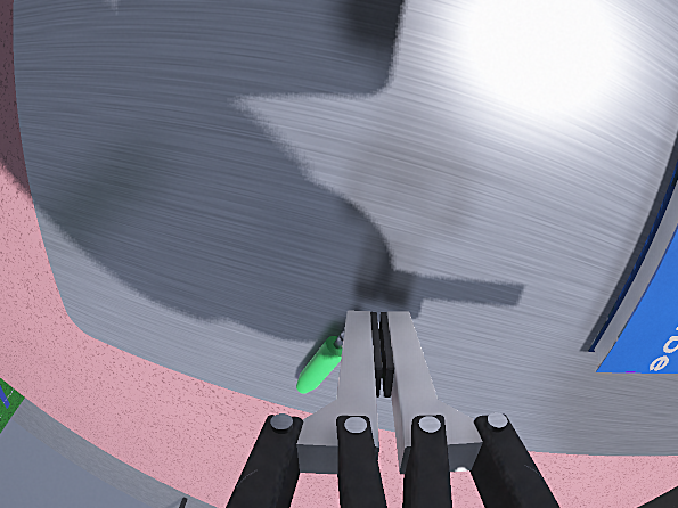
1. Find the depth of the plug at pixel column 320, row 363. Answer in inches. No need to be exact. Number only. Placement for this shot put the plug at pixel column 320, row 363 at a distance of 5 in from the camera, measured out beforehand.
5
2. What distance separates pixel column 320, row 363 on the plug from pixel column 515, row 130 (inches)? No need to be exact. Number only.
4
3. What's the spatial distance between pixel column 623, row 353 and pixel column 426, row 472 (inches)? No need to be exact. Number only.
4
